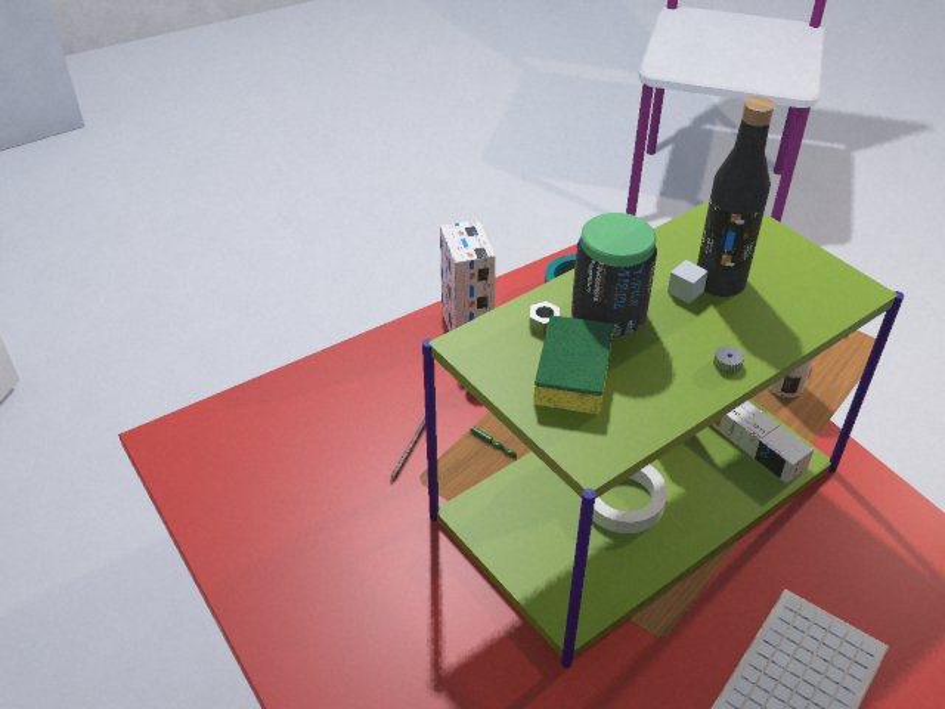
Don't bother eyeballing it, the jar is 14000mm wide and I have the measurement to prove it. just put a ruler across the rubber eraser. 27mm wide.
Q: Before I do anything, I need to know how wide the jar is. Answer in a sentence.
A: 14000mm can't be right. It looks like about 82mm.
